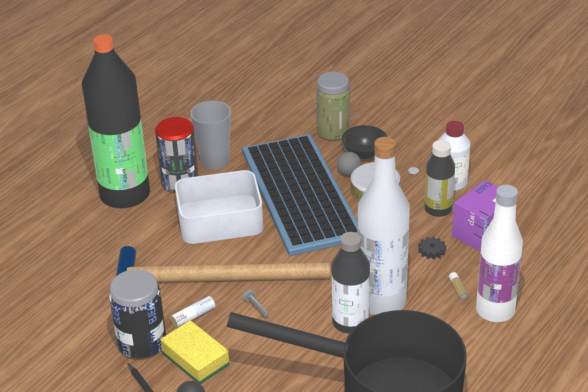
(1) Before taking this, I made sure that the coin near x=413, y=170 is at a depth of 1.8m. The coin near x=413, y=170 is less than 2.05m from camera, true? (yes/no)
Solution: yes
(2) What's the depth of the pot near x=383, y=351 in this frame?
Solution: 1.5m from the camera.
